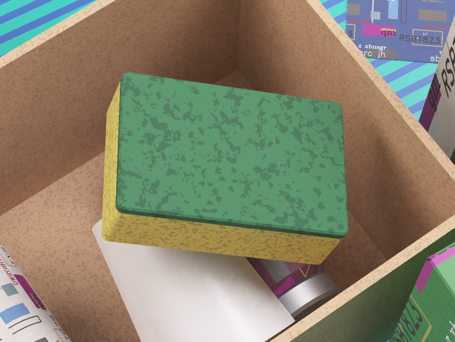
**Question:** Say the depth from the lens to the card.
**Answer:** Roughly 883 mm.

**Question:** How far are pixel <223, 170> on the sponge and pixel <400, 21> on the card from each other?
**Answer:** About 275 mm apart.

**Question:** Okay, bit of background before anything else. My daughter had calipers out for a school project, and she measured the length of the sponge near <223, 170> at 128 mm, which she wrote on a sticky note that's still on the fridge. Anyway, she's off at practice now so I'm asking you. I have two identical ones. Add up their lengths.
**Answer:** It works out to 256 mm.

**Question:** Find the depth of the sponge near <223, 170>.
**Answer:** The camera is 699 mm from the sponge near <223, 170>.

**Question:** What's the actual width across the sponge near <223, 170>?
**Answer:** 88 mm wide.

